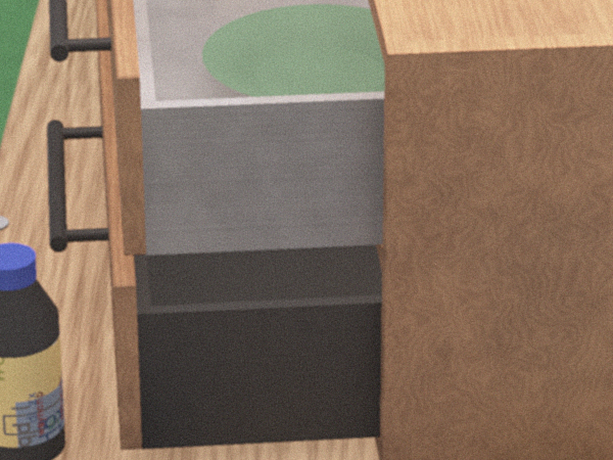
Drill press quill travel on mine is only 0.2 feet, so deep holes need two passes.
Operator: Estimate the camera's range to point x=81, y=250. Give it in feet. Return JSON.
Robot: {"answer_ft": 6}
